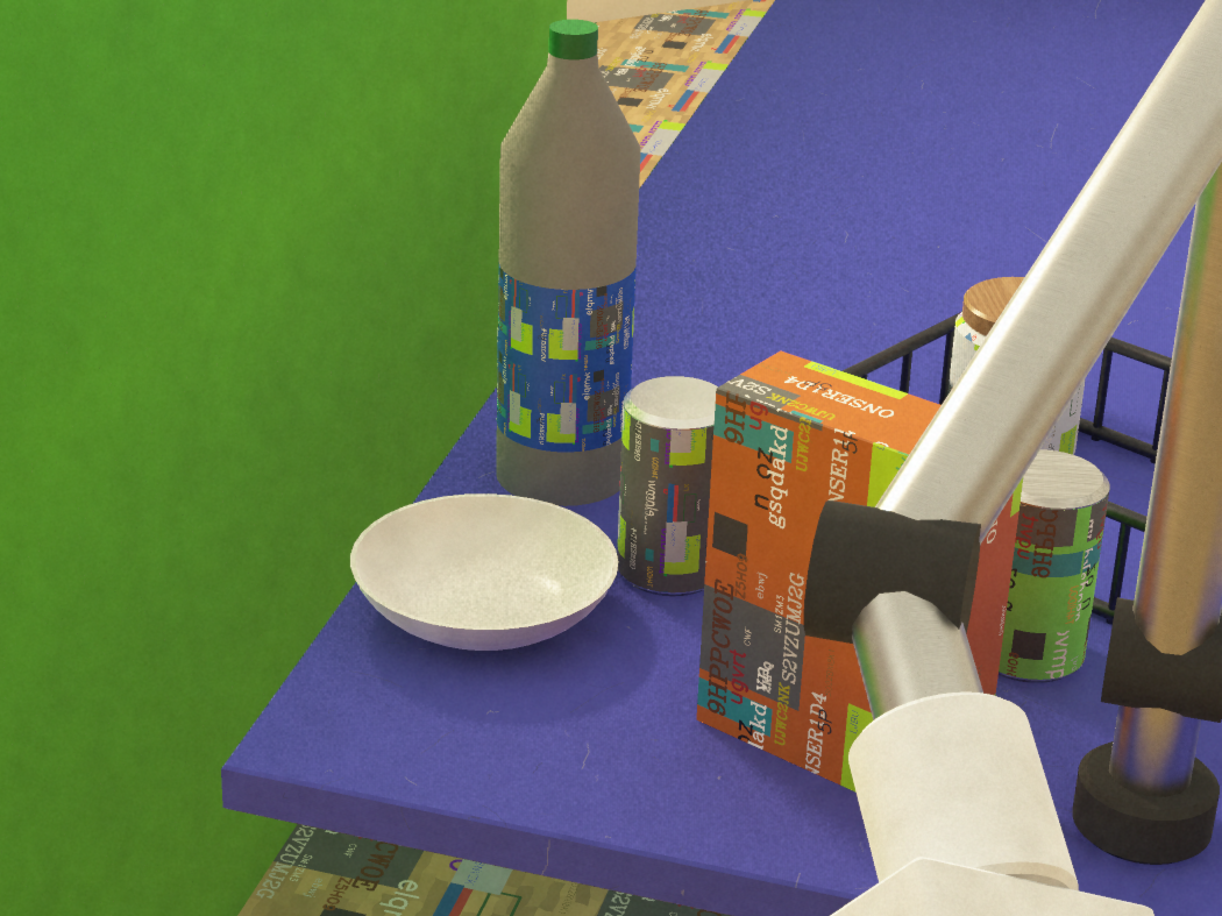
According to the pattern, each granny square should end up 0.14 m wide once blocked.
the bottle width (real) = 0.09 m.
